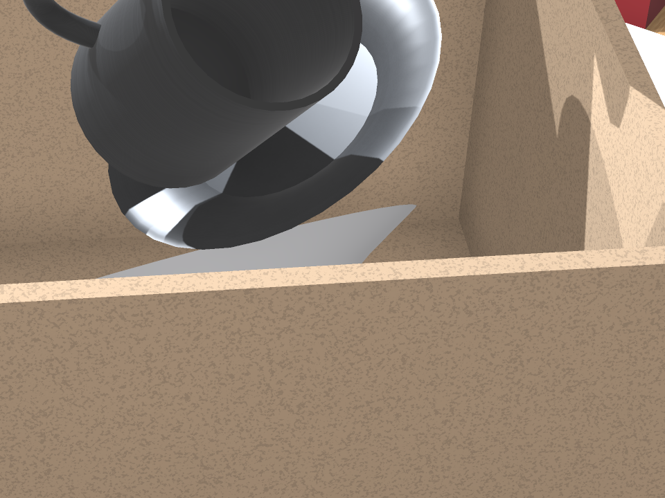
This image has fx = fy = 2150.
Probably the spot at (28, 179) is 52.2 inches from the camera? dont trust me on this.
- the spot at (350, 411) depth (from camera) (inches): 27.6
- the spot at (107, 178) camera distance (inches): 39.1
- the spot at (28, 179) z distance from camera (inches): 38.8
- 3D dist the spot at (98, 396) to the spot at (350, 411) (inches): 3.3
